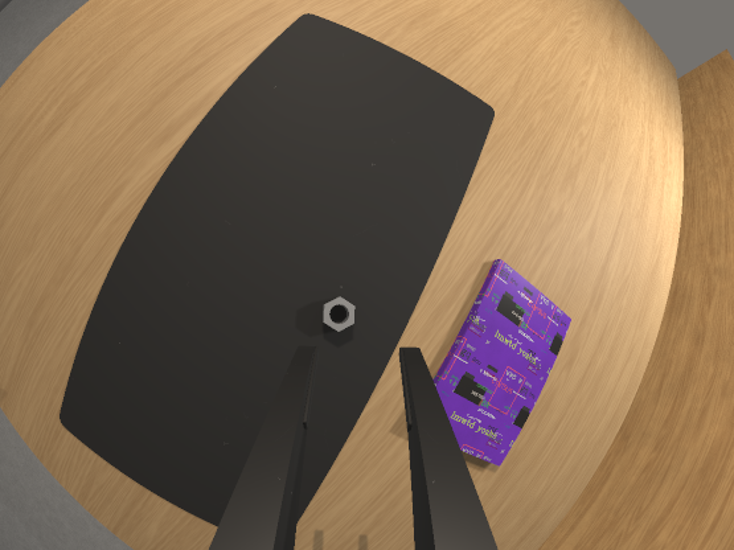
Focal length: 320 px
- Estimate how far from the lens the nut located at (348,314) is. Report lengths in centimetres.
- approx. 26.9 centimetres
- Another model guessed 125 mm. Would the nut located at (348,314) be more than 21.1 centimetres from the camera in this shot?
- yep
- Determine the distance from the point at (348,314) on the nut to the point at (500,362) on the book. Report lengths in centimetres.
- approx. 16.4 centimetres
